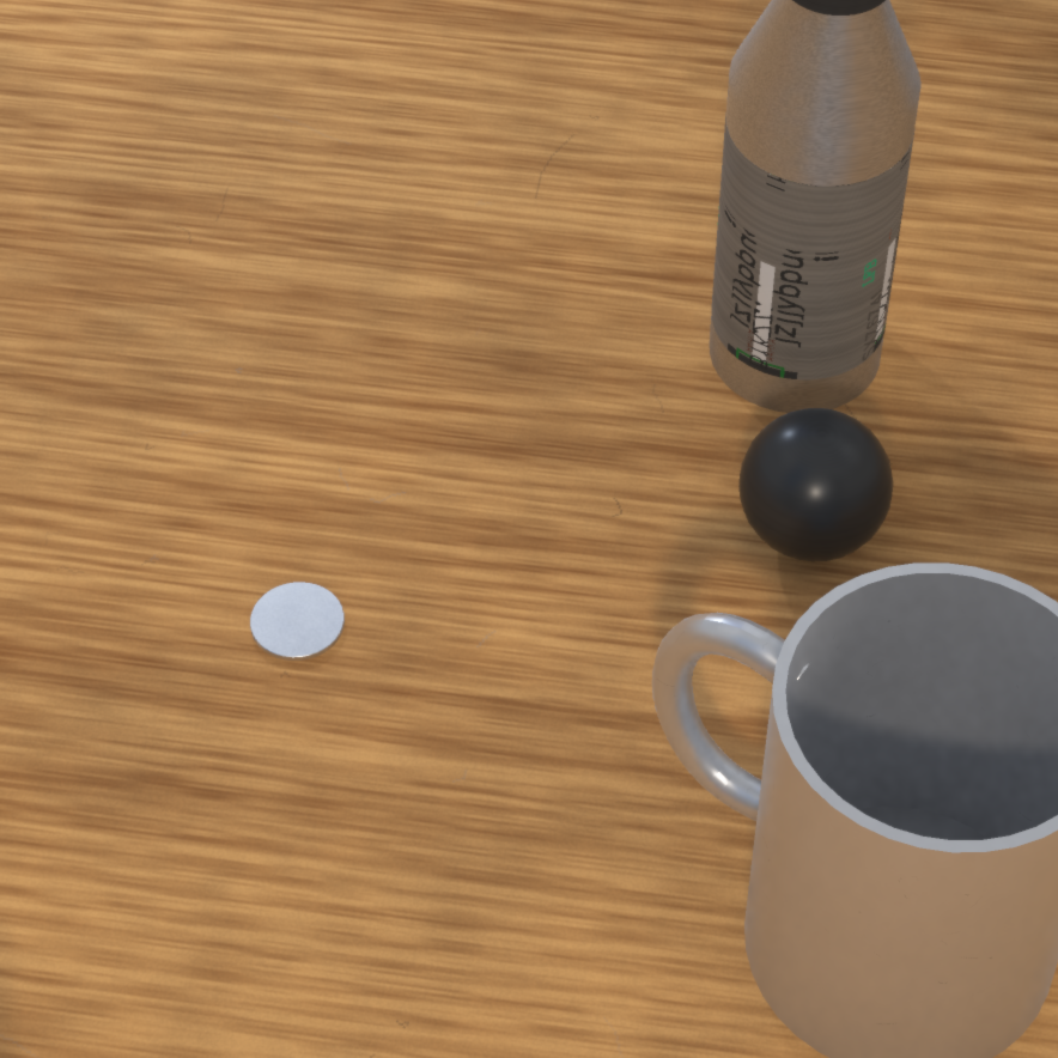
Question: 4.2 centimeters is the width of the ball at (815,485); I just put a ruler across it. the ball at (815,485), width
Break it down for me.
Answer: Actual span = 4.2 cm, as given
There's nothing to calculate: the width is 4.2 cm.
